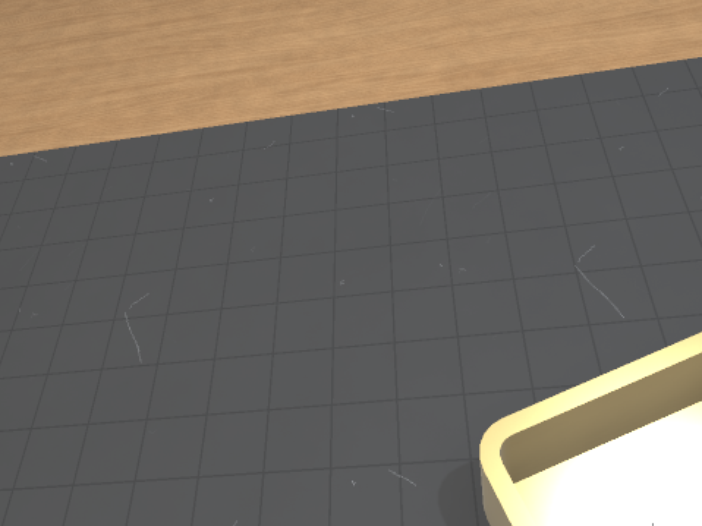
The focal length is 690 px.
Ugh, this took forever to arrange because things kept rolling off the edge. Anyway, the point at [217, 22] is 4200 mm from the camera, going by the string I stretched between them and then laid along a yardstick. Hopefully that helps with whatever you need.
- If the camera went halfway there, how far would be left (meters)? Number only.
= 2.1
